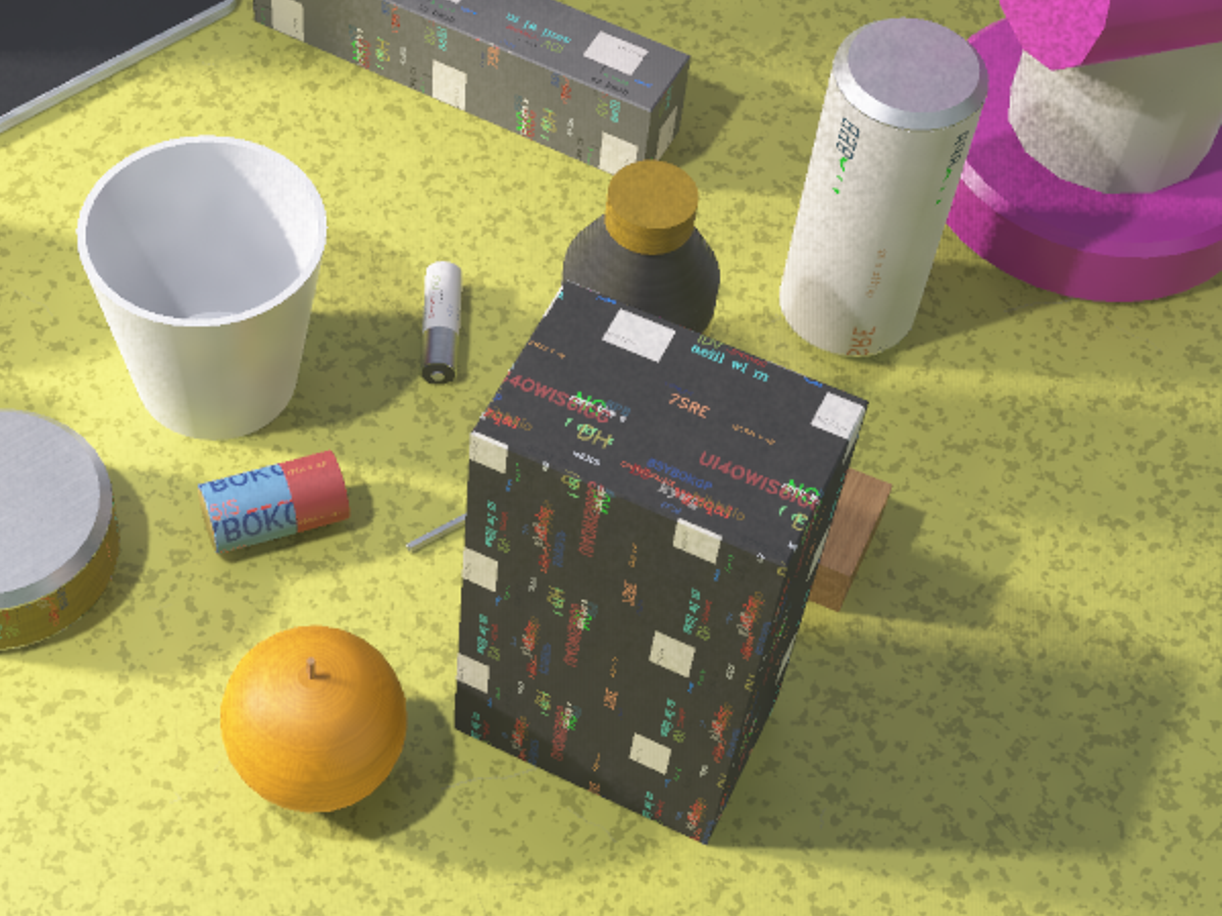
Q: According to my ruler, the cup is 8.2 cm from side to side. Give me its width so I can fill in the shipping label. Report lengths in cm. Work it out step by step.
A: True size = 8.2 cm, as given
There's nothing to calculate: the width is 8.2 cm.
